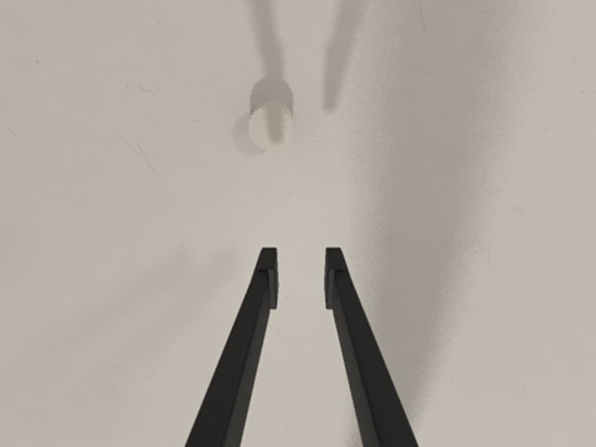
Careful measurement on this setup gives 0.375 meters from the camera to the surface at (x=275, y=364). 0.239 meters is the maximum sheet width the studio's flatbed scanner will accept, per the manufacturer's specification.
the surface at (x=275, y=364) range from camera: 0.375 meters
